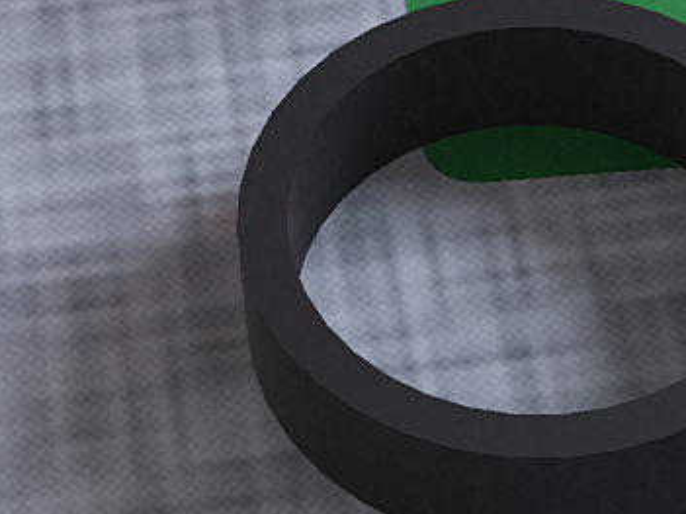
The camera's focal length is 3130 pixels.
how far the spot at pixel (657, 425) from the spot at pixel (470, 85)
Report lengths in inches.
3.2 inches
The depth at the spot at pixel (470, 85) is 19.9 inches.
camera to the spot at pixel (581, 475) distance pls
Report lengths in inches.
17.7 inches
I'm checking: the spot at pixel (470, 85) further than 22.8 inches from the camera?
no
